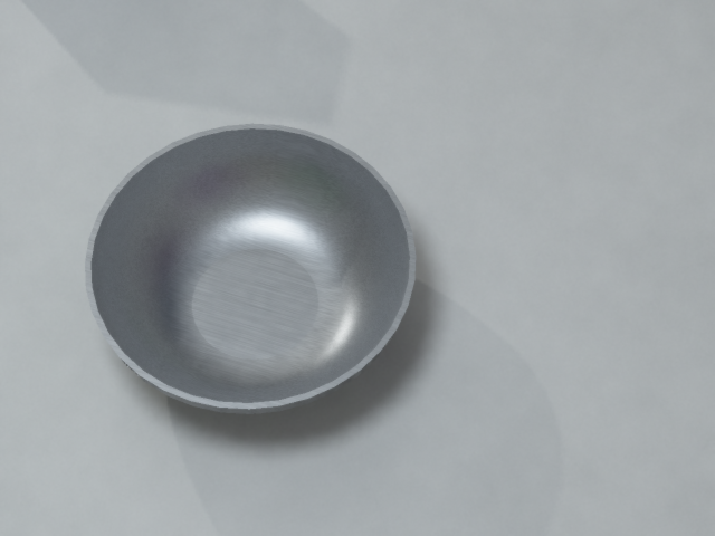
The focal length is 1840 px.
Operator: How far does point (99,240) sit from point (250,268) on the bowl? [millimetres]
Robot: 81 mm
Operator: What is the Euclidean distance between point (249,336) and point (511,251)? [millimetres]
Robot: 142 mm
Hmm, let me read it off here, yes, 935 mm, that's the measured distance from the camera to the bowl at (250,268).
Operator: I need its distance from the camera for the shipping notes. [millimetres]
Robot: 935 mm
